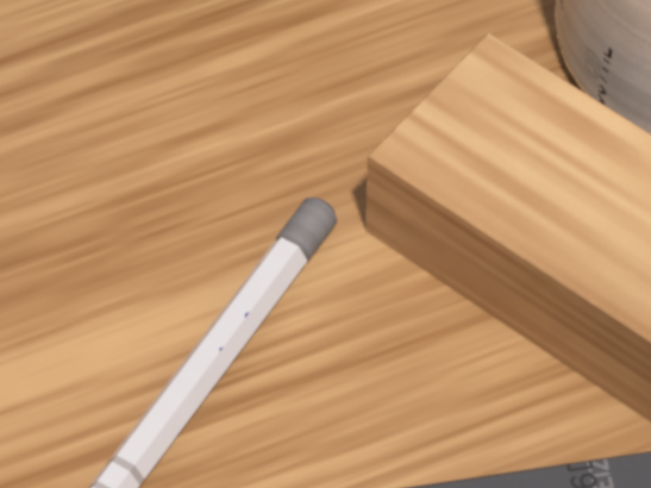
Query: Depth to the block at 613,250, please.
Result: 0.505m
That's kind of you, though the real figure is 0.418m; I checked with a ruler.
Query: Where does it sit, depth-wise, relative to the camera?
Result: 0.418m
